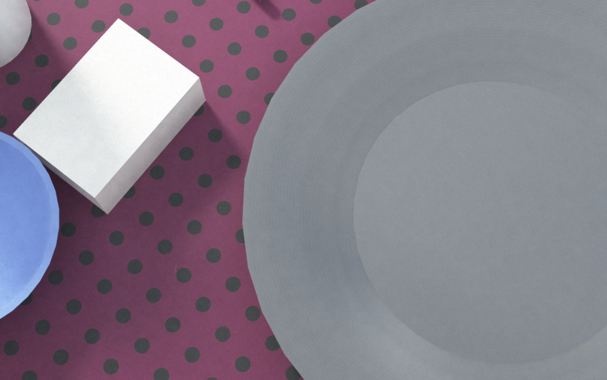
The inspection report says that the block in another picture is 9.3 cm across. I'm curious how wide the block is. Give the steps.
Distance from the camera ≈ 40.1 cm
Edge pixels: (59, 175), (164, 53)
Size in pixels = √((164 − 59)² + (175 − 53)²) = 161 px
Focal length ≈ 940 px
Actual size = distance from the camera × size in pixels ÷ focal length = 40.1 × 161 ÷ 940 = 6.9 cm
